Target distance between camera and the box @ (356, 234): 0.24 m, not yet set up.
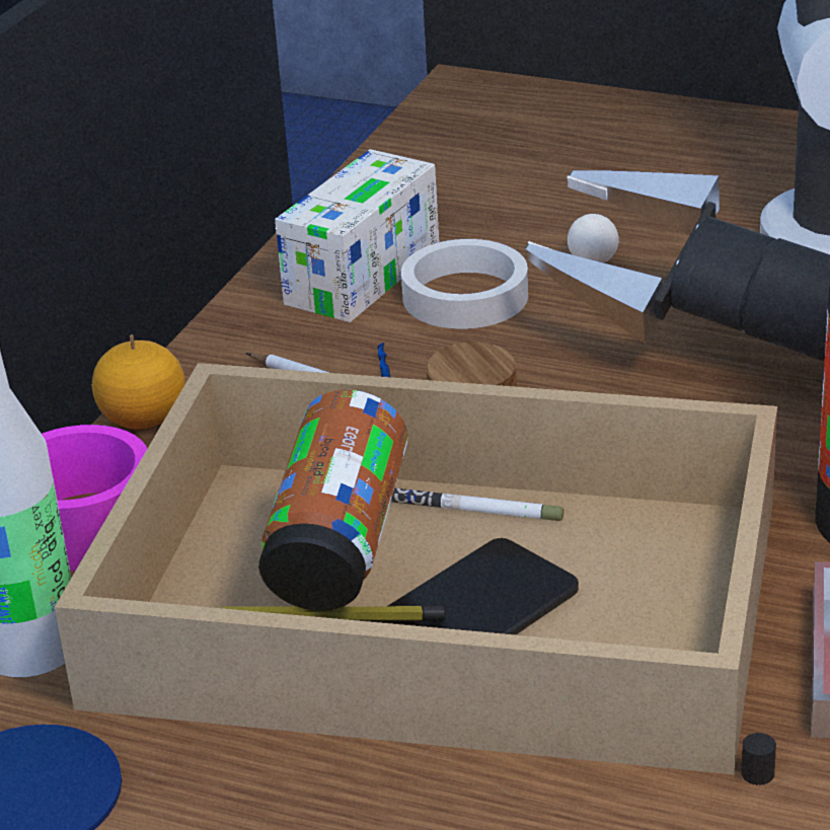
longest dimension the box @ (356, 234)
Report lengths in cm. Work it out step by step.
Depth ≈ 160.1 cm
Endpoints: (282, 292), (435, 180)
Apparent size = √((435 - 282)² + (292 - 180)²) = 190 px
Focal length ≈ 2100 px
True size = depth × apparent size / focal length = 160.1 × 190 / 2100 = 14.5 cm
